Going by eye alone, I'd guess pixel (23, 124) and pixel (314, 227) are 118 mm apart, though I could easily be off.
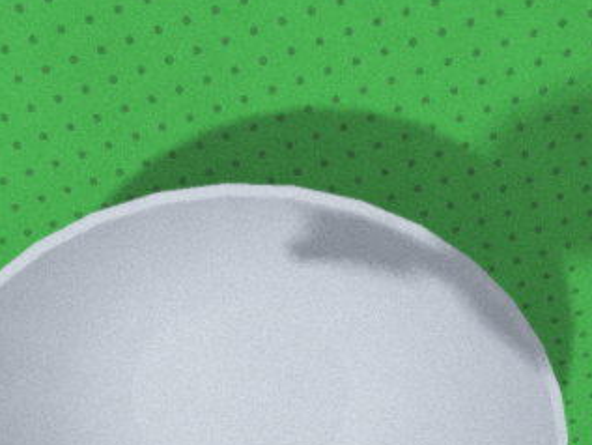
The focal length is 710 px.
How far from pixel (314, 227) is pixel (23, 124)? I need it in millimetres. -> 100 mm
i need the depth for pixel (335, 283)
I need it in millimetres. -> 243 mm
